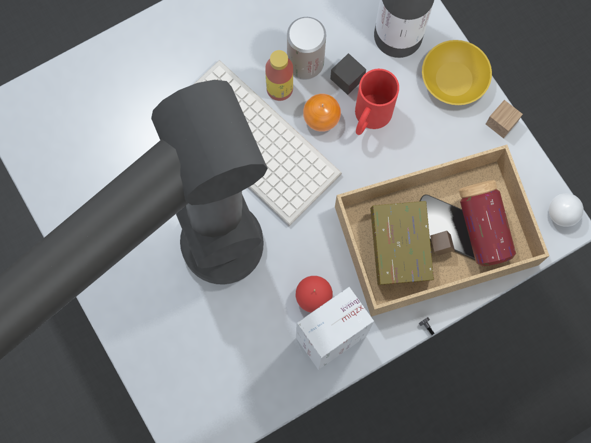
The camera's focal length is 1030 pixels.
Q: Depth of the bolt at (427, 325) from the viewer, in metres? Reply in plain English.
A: I'd estimate 1.71 m.
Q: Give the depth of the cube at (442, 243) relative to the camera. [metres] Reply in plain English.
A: 1.71 m or so.
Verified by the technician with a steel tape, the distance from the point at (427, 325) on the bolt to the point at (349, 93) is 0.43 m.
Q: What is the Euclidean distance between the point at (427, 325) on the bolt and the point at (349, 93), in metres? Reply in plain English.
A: It comes to 0.43 m.
